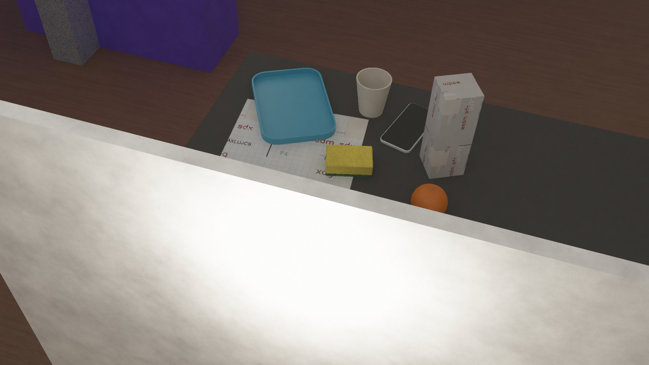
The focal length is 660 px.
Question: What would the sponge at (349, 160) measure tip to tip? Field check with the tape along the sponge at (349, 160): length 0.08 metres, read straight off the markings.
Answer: 0.08 metres end to end.

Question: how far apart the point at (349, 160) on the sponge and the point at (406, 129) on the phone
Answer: It comes to 0.16 metres.

